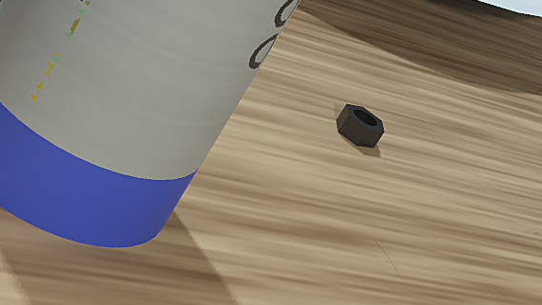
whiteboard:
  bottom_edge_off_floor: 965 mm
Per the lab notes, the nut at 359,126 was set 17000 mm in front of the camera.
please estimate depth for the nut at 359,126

17000 mm can't be right. It looks like about 355 mm.

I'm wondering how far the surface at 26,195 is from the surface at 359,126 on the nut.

115 mm

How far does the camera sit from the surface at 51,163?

255 mm

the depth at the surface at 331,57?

396 mm

